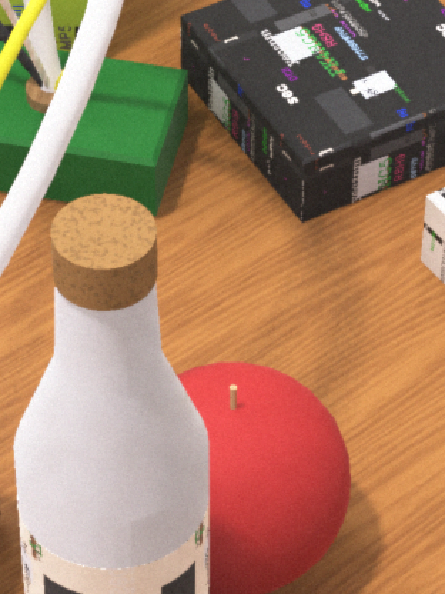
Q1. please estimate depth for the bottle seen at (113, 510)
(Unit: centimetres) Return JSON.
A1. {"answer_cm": 82.5}

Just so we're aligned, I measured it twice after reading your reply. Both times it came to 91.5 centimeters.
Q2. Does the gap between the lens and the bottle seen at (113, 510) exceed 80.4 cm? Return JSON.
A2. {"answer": true}

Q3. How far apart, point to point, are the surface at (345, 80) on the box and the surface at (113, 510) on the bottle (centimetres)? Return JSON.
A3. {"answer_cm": 37.6}

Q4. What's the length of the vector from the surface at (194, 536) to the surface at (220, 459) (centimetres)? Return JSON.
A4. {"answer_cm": 8.6}

